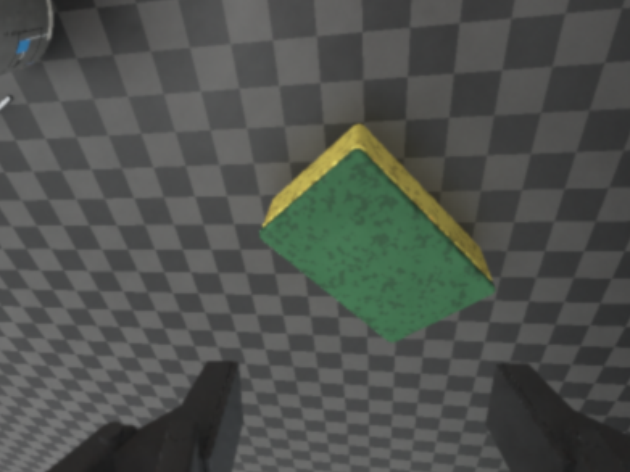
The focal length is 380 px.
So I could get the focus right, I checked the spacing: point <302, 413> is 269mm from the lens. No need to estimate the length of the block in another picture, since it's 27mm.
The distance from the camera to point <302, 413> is 269mm.
